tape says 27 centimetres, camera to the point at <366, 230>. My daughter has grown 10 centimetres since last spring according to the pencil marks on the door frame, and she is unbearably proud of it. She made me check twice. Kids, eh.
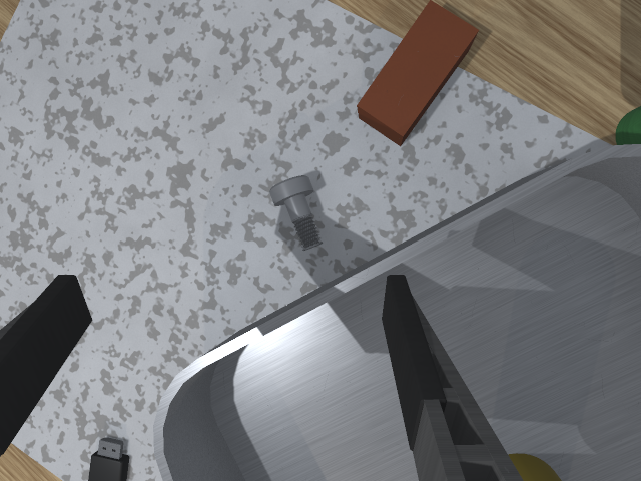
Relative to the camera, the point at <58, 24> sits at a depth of 30 centimetres.
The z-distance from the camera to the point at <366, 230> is 27 centimetres.
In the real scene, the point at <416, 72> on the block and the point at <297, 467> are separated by 26 centimetres, point to point.
